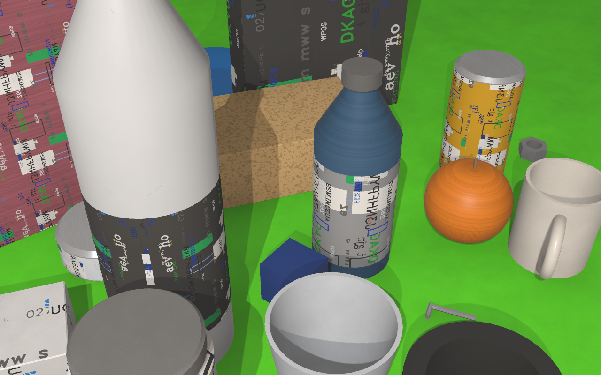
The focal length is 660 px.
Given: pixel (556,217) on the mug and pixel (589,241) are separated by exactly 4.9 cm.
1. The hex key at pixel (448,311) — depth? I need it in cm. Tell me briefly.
Depth: 54 cm.
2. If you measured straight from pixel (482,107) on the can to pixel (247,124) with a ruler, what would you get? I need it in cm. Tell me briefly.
22.5 cm
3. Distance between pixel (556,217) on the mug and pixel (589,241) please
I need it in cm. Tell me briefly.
I get 4.9 cm.
